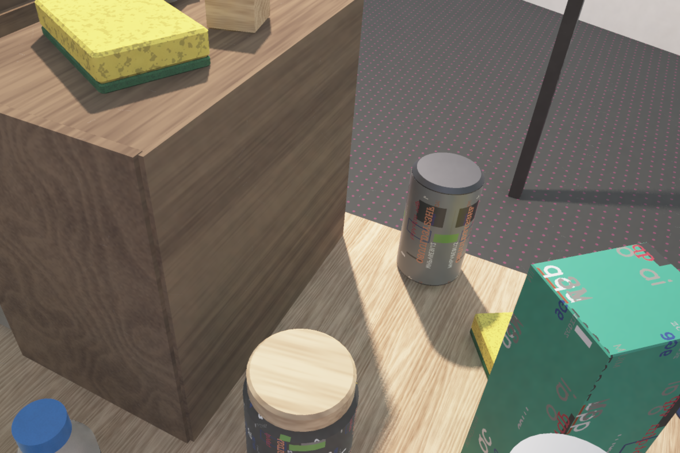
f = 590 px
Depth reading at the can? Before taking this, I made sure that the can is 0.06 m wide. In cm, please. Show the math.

Actual size: about 6.0 cm (given)
Opposite edges: (404, 210), (471, 227)
Apparent size = sqrt((471 - 404)^2 + (227 - 210)^2) = 69 px
Depth = focal length * actual size / apparent size = 590 * 6.0 / 69 = 51.3 cm
